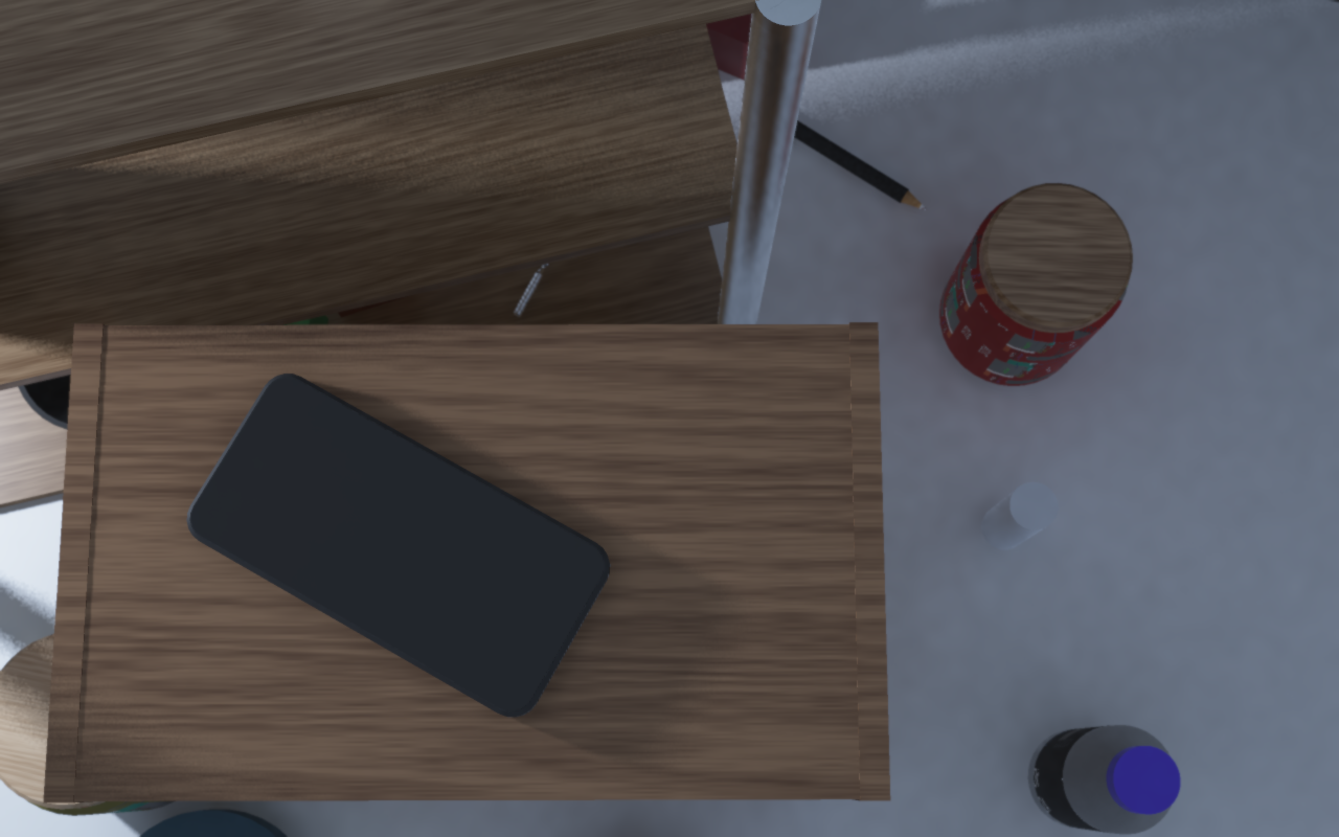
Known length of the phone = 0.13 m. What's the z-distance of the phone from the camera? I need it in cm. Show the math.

True span ≈ 13.0 cm (given)
Edge pixels: (228, 445), (571, 641)
Apparent span = √((571 - 228)² + (641 - 445)²) = 395 px
Focal length ≈ 1770 px
Depth = focal length × true span / apparent span = 1770 × 13.0 / 395 = 58.3 cm
